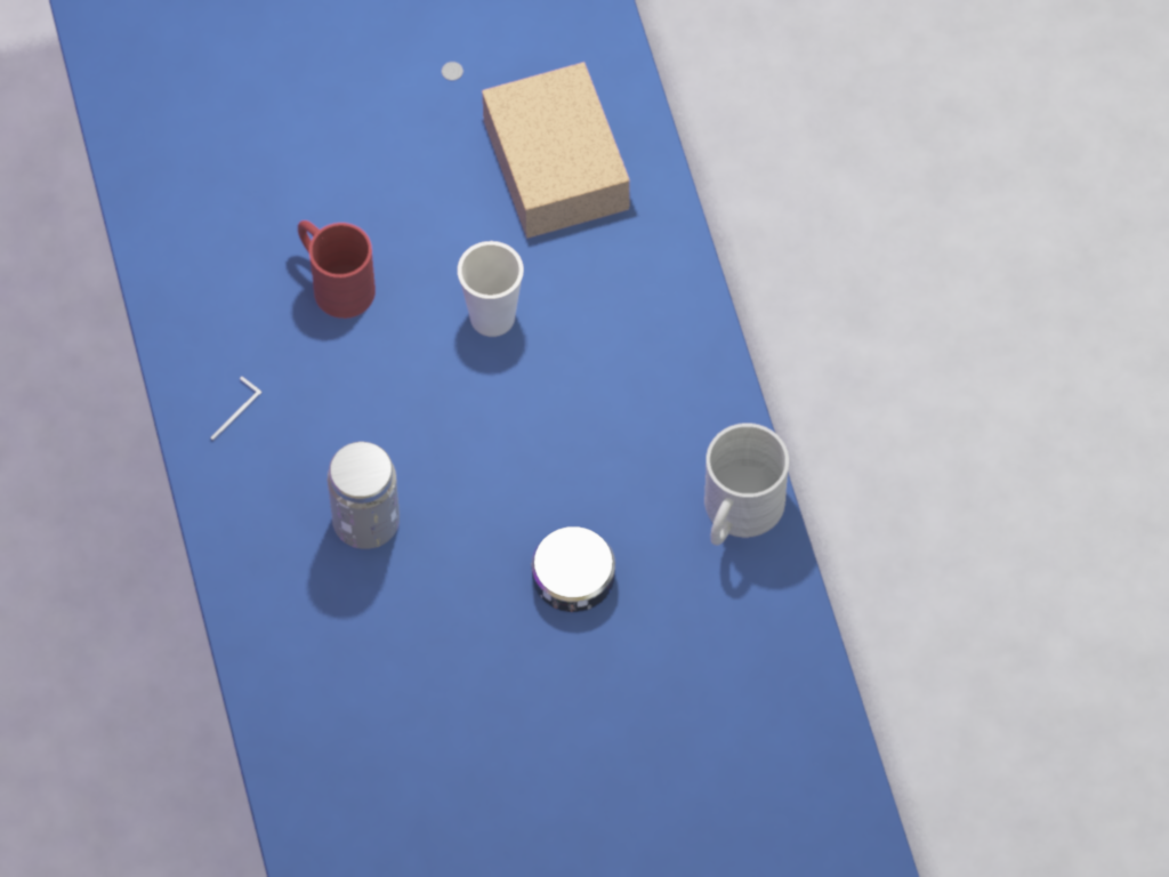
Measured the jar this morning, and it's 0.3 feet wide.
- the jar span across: 0.3 feet.
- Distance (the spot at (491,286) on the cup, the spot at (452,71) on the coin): 1.3 feet.
